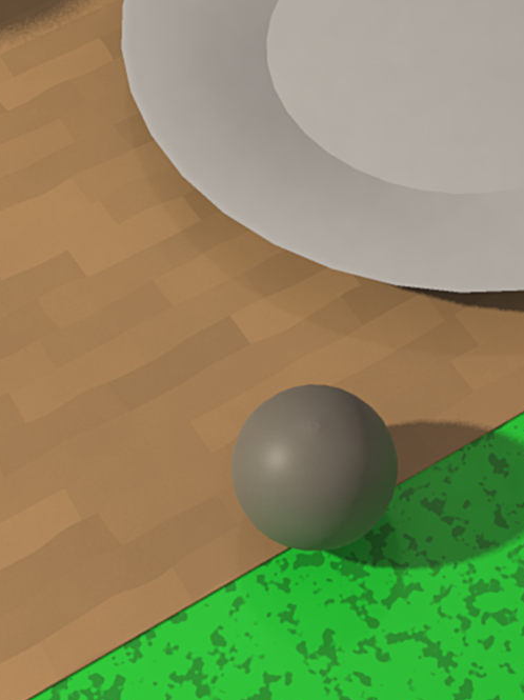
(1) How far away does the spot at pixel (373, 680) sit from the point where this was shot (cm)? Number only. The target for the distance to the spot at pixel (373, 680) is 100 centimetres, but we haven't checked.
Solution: 38.3
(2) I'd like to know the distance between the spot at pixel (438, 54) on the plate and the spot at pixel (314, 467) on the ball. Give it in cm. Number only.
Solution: 18
